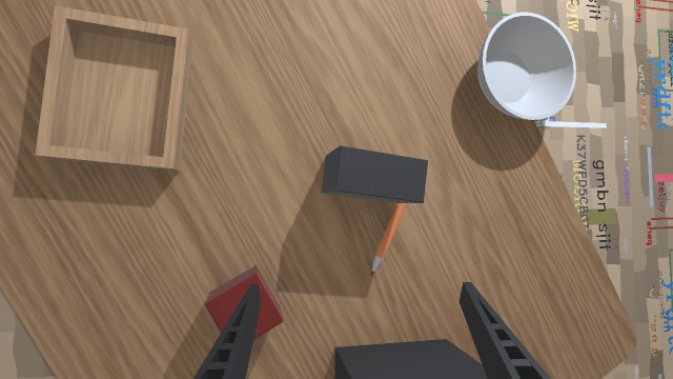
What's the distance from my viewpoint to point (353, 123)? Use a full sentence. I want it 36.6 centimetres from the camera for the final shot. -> The camera sees point (353, 123) at a depth of 30.9 centimetres.
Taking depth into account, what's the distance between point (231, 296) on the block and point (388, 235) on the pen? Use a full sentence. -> Measured in 3D, the distance from point (231, 296) on the block to point (388, 235) on the pen is 13.3 centimetres.
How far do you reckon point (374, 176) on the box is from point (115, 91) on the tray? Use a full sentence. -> A straight line from point (374, 176) on the box to point (115, 91) on the tray would be 20.1 centimetres long.
